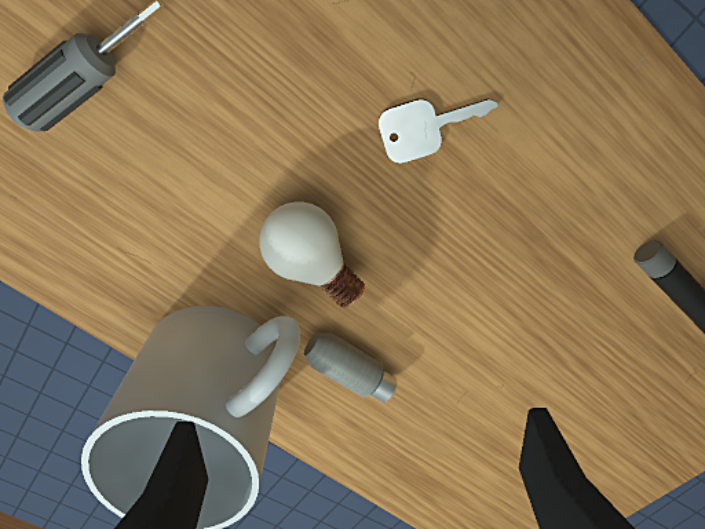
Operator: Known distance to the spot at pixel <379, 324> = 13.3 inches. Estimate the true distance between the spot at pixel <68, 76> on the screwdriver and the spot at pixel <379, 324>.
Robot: 8.2 inches
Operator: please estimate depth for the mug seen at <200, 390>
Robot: 10.7 inches
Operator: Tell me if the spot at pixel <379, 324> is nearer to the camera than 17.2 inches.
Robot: yes
